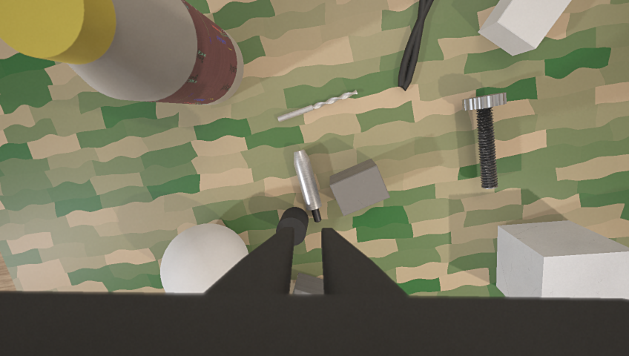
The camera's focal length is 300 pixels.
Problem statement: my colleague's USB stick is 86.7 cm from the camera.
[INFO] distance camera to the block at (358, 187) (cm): 18.8
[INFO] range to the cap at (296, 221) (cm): 20
